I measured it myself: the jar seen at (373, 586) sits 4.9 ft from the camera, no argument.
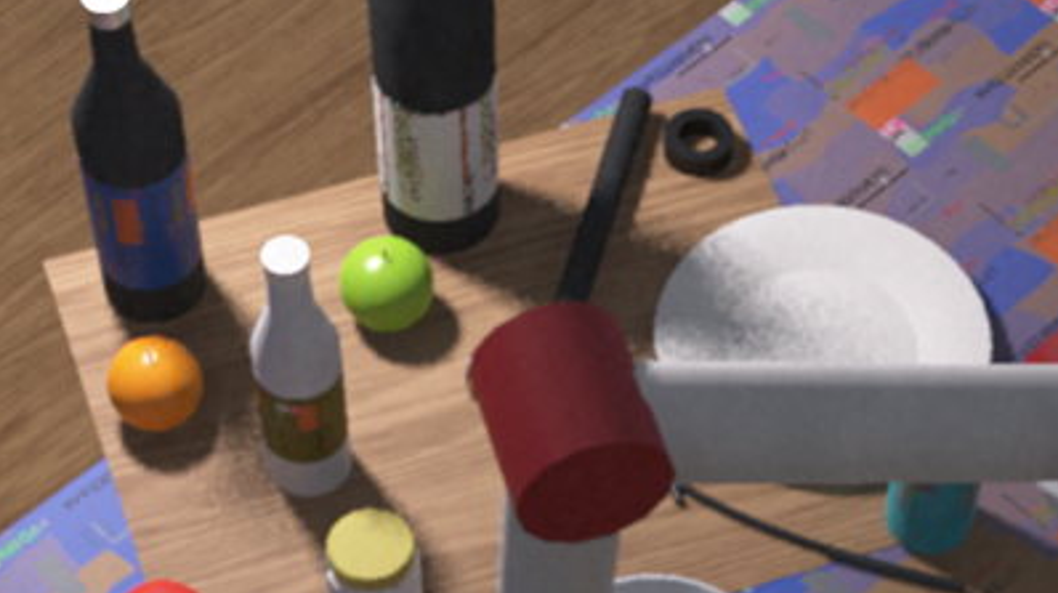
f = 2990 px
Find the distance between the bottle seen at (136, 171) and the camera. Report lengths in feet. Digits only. 5.2
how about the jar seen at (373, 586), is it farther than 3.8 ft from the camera Yes
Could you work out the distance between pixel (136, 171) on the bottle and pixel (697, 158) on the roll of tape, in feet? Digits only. 1.1
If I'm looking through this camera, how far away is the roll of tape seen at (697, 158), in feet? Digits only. 5.7
